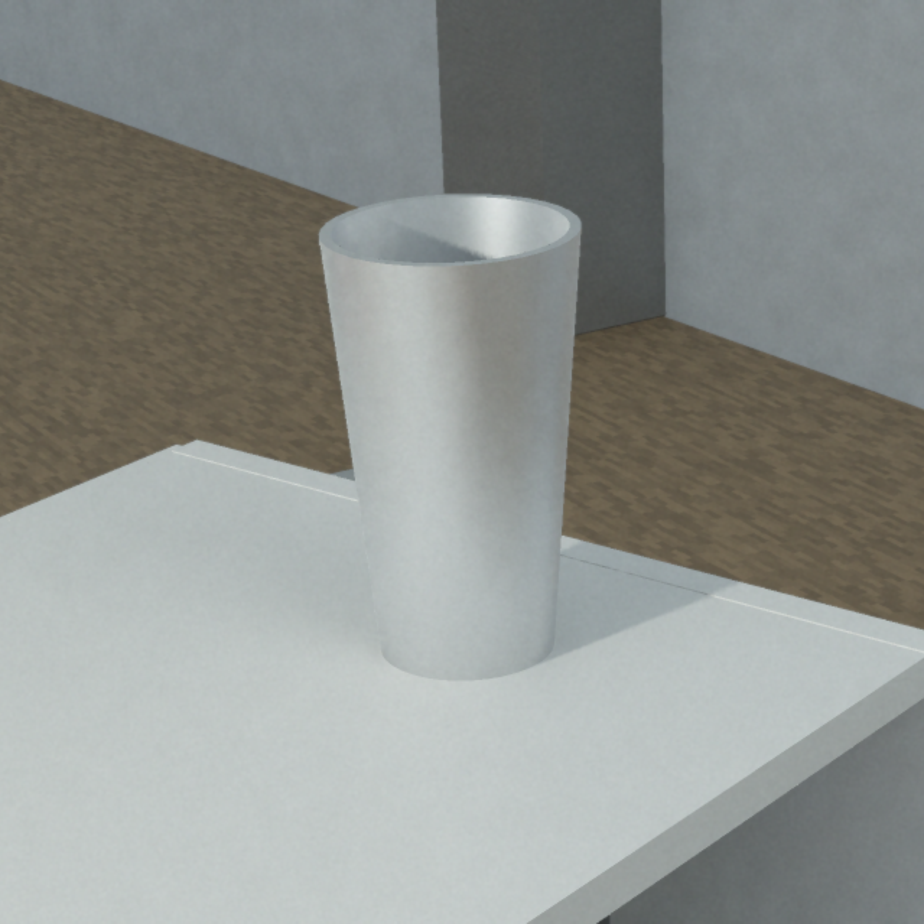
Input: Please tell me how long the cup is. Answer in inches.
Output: 5 in.
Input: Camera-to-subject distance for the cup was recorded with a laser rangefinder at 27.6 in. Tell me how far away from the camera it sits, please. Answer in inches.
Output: 27.6 in.
